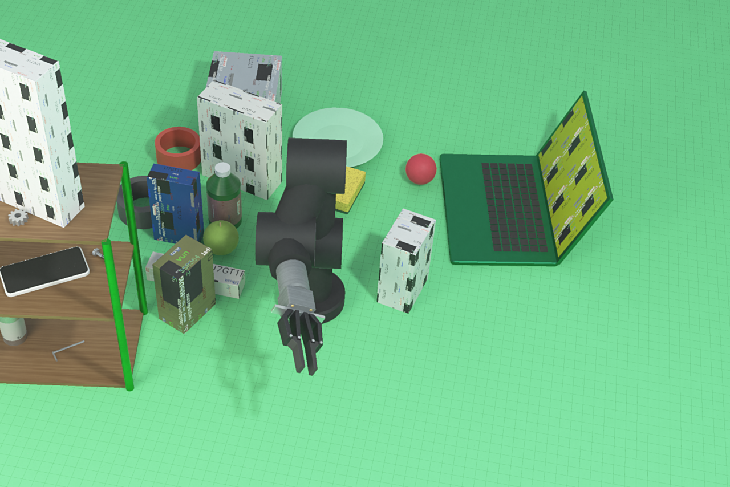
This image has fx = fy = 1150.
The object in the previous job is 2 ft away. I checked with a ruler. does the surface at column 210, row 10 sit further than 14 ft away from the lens No.
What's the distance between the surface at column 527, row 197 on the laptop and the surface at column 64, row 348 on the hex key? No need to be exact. 3 ft.
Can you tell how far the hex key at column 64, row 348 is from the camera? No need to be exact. 7 ft.
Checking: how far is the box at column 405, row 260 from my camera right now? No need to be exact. 7 ft.
